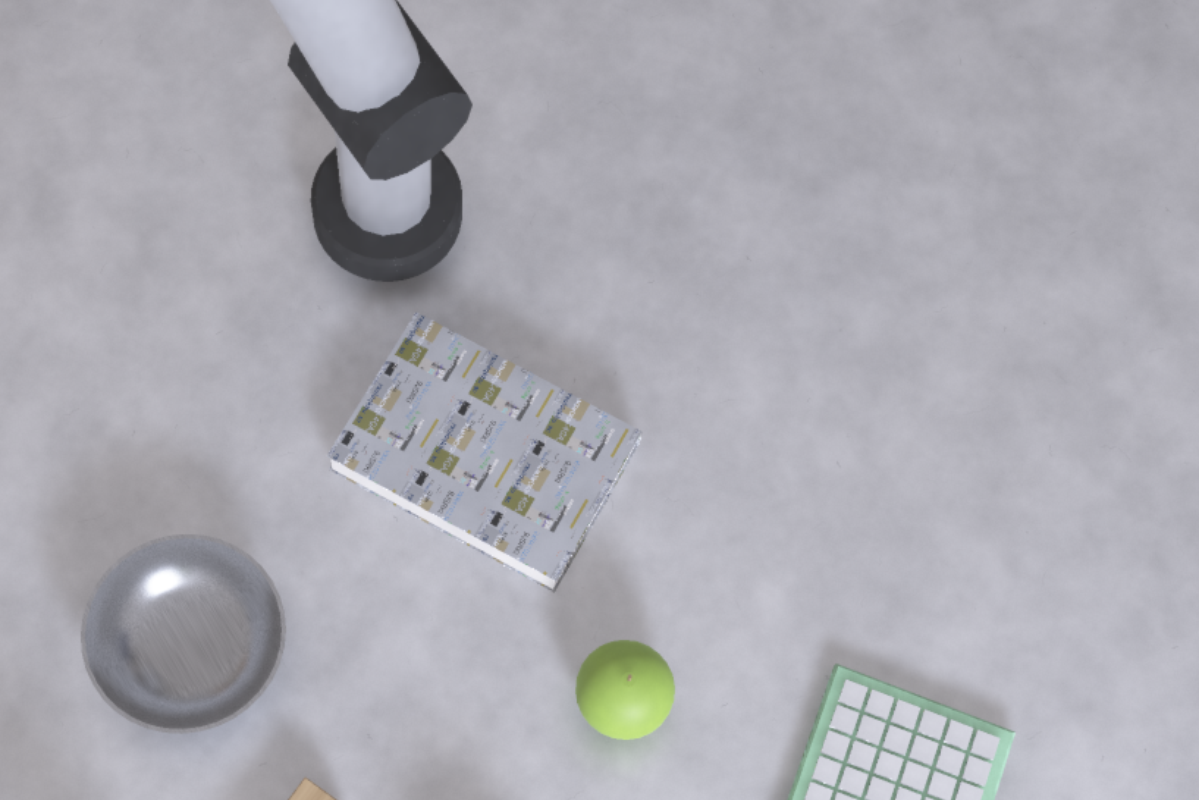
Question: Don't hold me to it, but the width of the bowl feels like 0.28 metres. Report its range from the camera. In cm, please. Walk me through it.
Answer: Real span ≈ 13.9 cm
Edge pixels: (110, 706), (255, 561)
Apparent span = sqrt((255 - 110)^2 + (706 - 561)^2) = 205 px
Focal length ≈ 2080 px
Depth = focal length * real span / apparent span = 2080 * 13.9 / 205 = 141.0 cm
